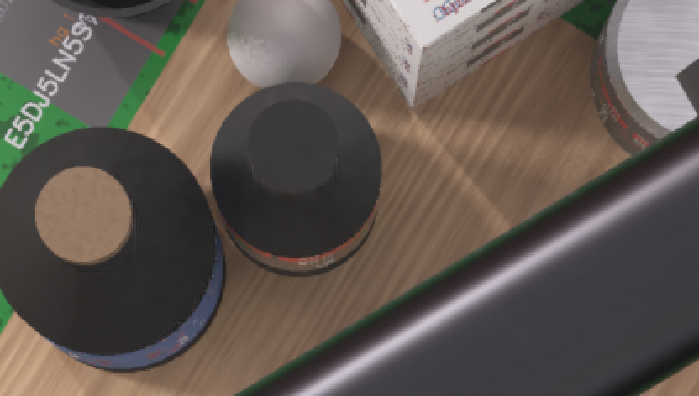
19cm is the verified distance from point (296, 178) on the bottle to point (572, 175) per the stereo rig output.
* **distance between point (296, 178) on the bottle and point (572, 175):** 19cm.
